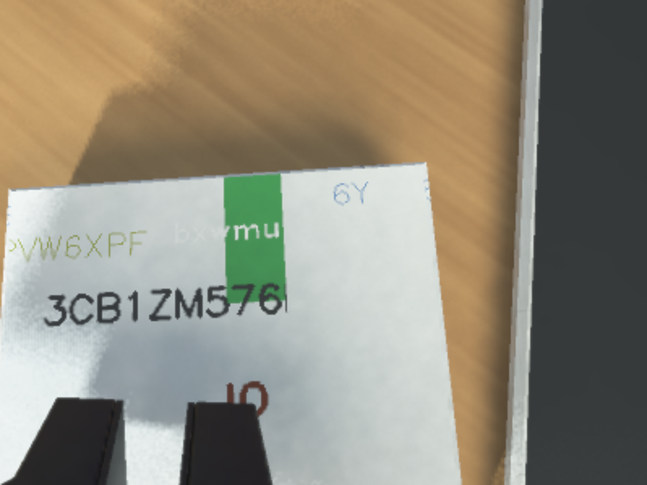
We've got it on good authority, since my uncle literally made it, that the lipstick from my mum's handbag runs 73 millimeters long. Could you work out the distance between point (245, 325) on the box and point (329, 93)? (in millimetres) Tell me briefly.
Taking depth into account, point (245, 325) on the box and point (329, 93) are 58 millimeters apart.
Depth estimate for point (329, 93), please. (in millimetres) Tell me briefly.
Point (329, 93) sits 174 millimeters from the camera.
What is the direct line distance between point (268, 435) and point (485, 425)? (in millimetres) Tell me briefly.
From point (268, 435) to point (485, 425) it is 42 millimeters.
